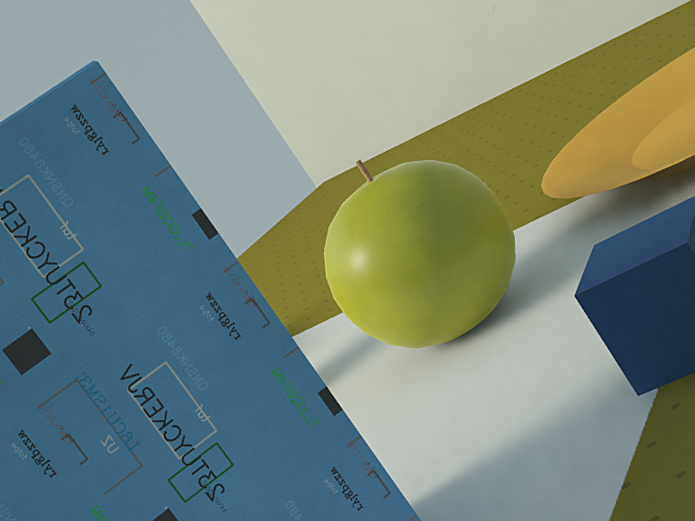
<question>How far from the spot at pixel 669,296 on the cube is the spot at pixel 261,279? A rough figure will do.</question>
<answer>61 cm</answer>
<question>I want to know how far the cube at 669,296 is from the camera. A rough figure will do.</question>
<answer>40 cm</answer>
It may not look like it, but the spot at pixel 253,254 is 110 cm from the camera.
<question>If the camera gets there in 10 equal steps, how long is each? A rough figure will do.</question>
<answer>11 cm</answer>
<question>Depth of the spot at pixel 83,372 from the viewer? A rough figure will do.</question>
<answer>35 cm</answer>
